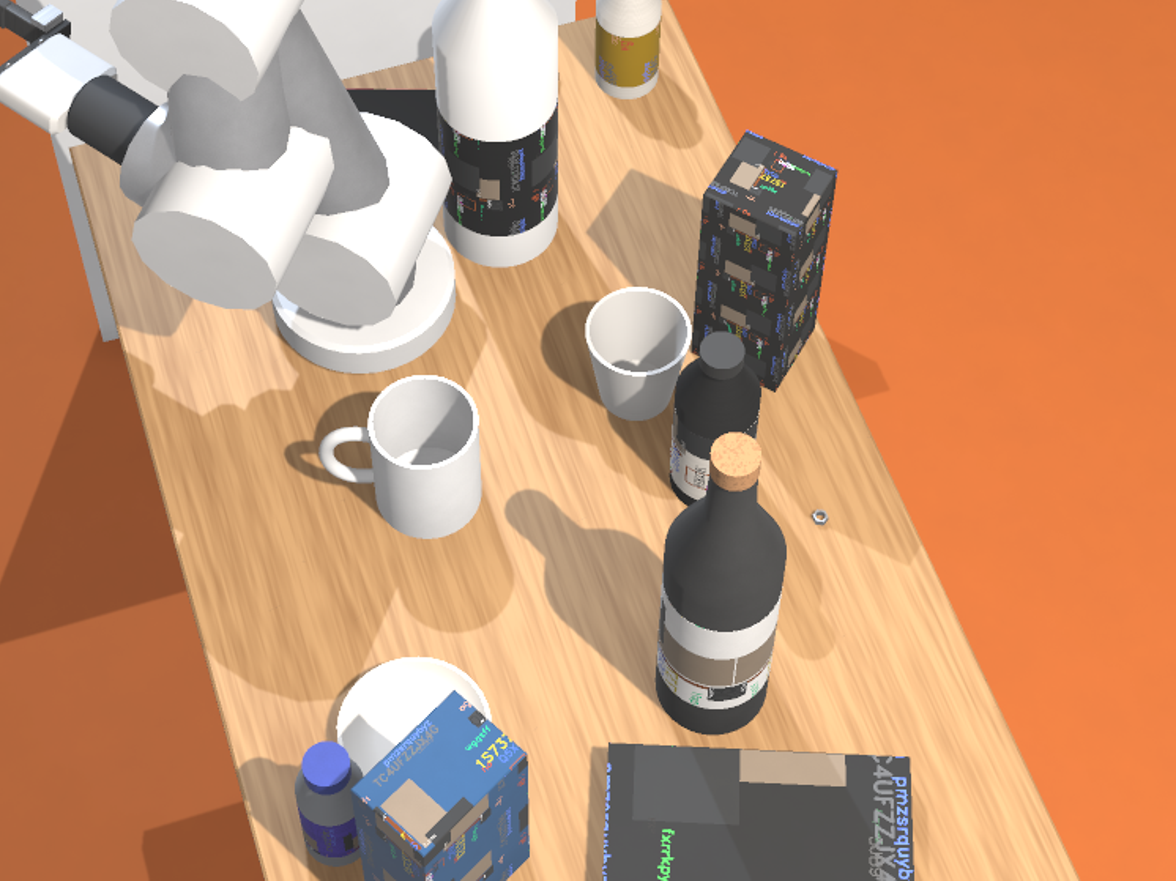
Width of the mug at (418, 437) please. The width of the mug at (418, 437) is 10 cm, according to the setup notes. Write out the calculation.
True size = 10.0 cm (from the question)
No estimate is needed, so the answer is 10.0 cm.
